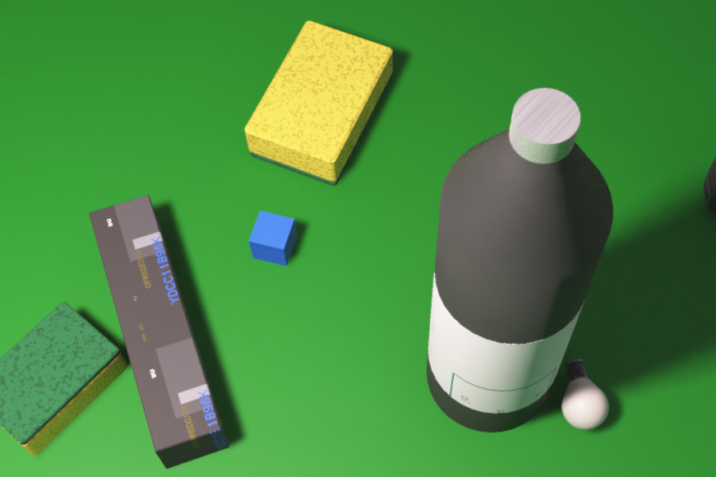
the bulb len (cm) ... 4.2
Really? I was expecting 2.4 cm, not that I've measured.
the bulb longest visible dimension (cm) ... 4.2
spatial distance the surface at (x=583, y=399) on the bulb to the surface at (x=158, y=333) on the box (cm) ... 28.8
